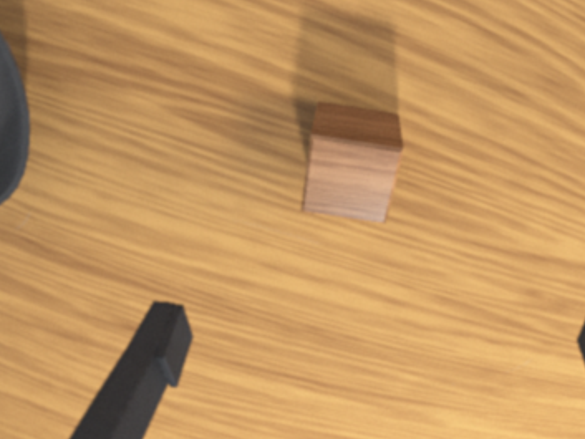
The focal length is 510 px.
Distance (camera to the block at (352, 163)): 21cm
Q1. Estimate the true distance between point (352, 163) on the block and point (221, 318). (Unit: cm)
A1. 16.6cm

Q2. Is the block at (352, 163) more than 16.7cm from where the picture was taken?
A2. yes

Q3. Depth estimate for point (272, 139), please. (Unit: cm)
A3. 25.1cm

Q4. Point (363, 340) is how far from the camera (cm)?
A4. 32.9cm

